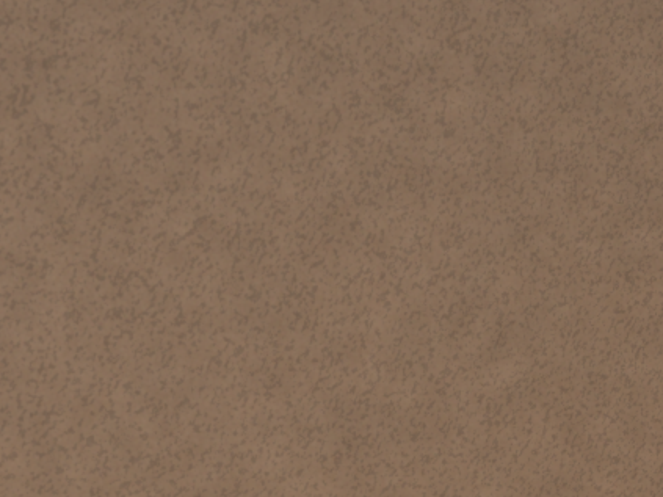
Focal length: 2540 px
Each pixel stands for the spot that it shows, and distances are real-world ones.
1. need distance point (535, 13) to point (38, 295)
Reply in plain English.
From point (535, 13) to point (38, 295) it is 81 millimetres.
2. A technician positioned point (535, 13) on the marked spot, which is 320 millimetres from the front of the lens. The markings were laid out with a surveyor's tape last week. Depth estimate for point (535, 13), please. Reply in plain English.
Point (535, 13) has a depth from the camera of 320 millimetres.
